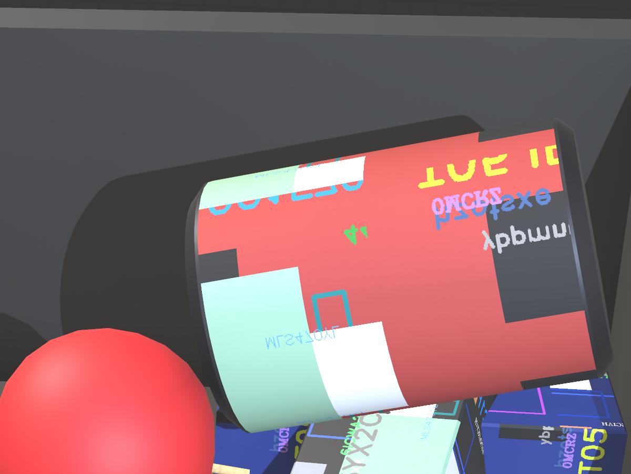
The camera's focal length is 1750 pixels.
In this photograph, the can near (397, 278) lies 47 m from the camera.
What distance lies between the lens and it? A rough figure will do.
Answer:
That 47 m doesn't fit this picture. I'd estimate 47cm.
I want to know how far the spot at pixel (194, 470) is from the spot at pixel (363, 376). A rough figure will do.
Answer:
approximately 5cm
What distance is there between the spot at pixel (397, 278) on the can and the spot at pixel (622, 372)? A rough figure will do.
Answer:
approximately 18cm
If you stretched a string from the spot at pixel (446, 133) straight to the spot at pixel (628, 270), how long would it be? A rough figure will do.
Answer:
approximately 8cm
